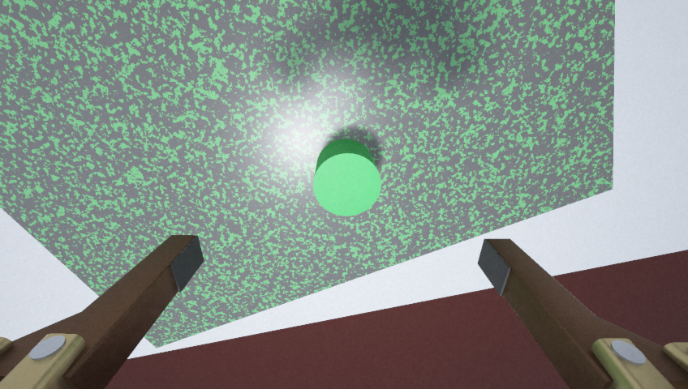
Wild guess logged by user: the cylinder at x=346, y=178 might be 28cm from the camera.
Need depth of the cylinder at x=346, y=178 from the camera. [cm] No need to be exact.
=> 21cm
